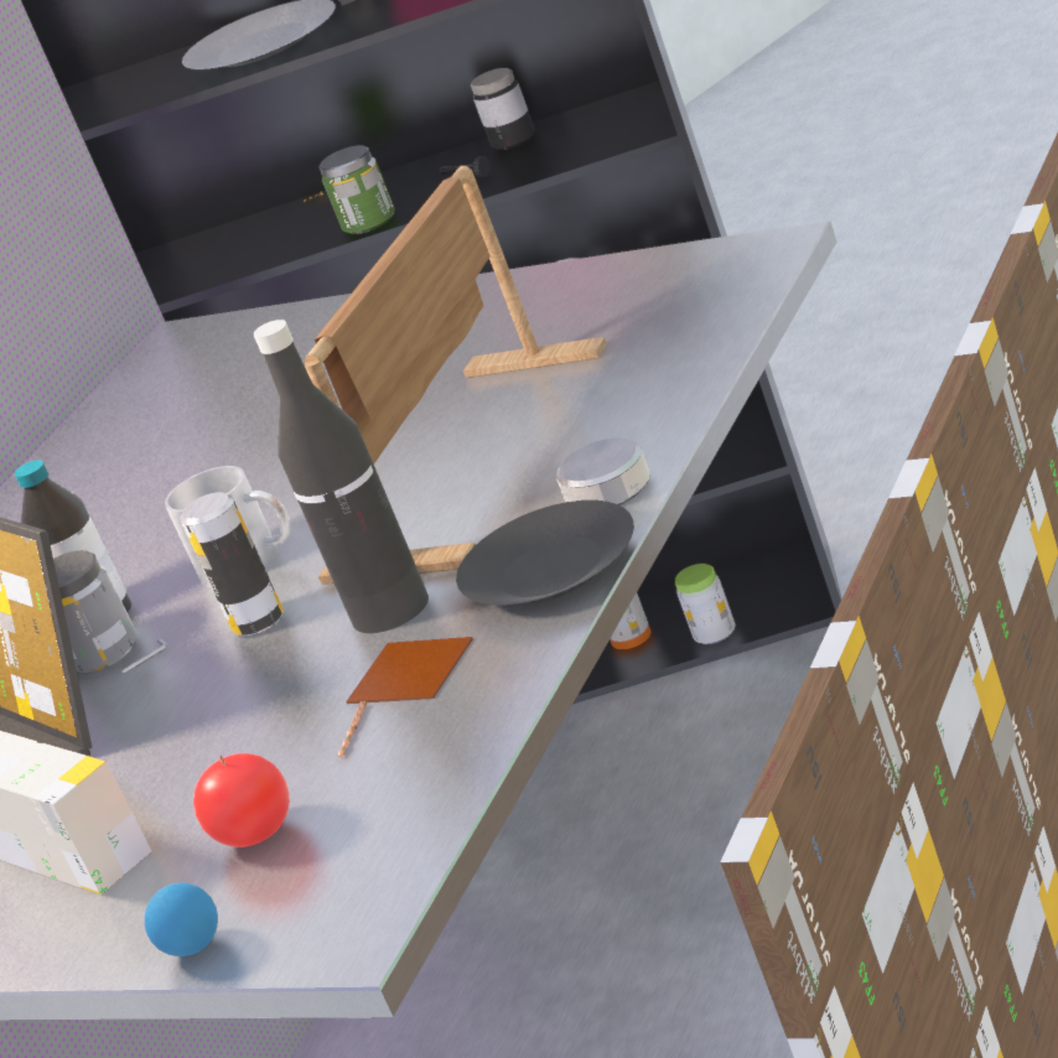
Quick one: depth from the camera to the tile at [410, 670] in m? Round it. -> 2.3 metres
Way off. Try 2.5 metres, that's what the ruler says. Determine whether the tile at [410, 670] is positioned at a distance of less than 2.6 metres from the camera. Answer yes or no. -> Yes
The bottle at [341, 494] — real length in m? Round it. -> 0.3 metres
